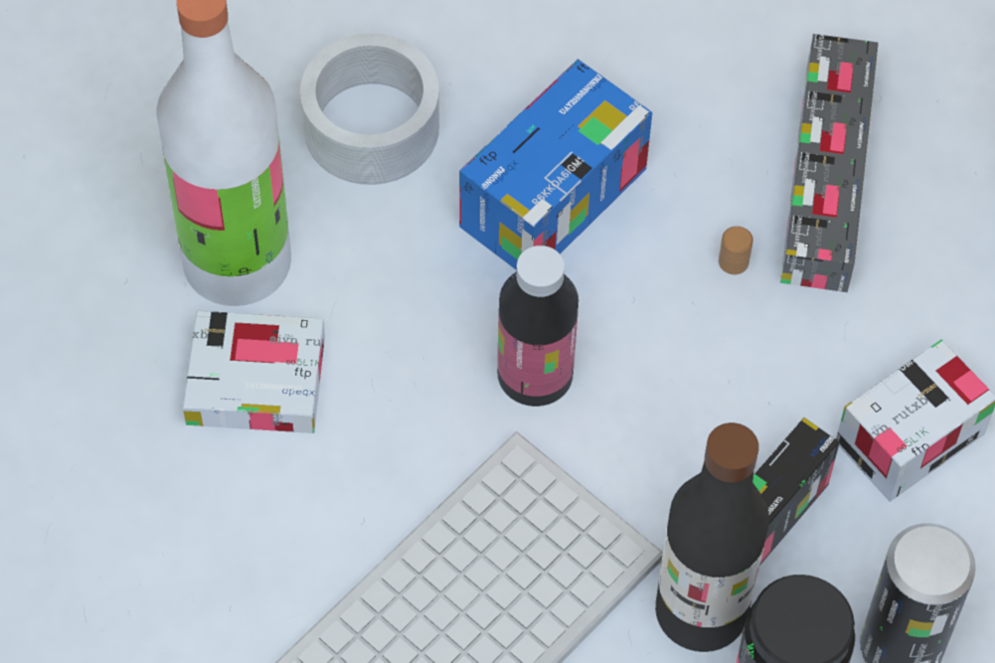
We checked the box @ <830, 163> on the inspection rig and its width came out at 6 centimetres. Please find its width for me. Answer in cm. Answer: 6 centimetres
